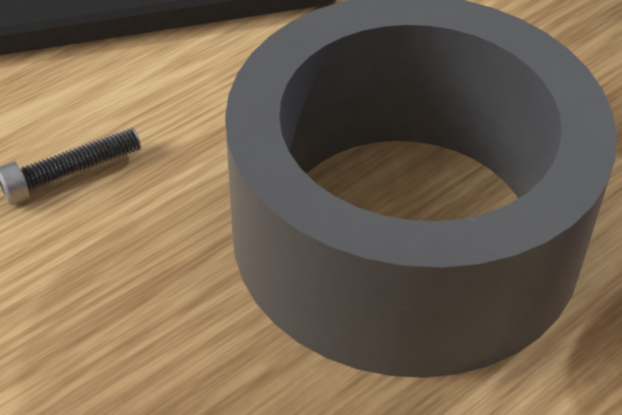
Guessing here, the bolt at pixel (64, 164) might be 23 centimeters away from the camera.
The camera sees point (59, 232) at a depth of 33 centimeters.
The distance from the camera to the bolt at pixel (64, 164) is 34 centimeters.
